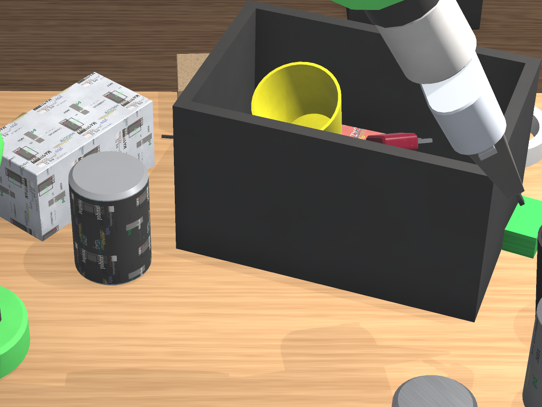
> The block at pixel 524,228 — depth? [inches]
Approx. 59.7 in.
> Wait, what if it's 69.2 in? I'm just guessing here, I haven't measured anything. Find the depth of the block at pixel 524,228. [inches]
Approx. 59.7 in.
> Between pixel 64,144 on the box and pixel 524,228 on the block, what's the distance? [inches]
Approx. 18 in.
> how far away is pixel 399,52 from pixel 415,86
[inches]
Approx. 15.5 in.
